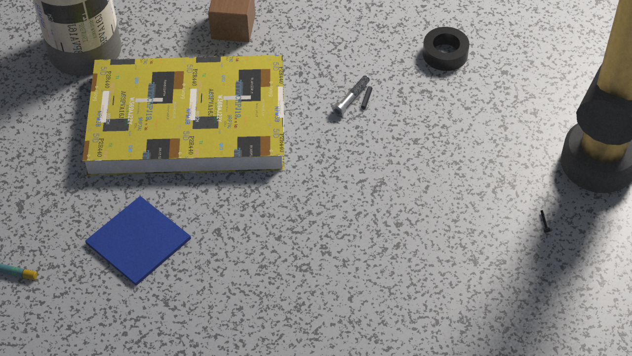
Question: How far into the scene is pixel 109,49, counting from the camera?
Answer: about 4.5 ft

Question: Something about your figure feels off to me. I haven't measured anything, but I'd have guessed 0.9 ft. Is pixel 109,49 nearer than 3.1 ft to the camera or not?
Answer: no

